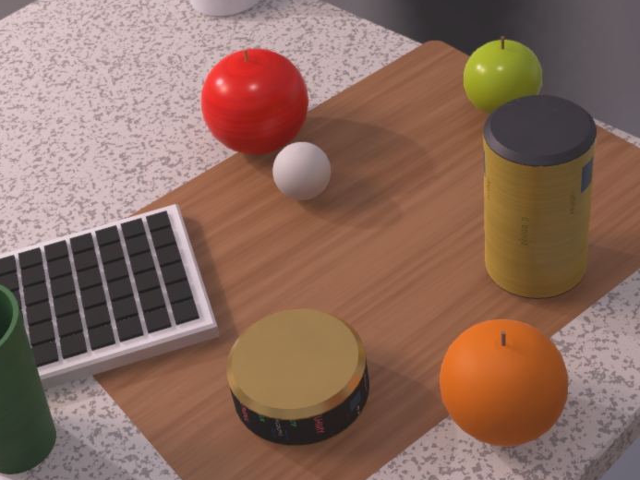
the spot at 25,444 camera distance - 0.641 meters
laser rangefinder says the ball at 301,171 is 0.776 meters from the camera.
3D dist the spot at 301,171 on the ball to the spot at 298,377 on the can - 0.187 meters
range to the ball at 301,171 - 0.776 meters
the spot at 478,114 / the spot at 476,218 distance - 0.12 meters
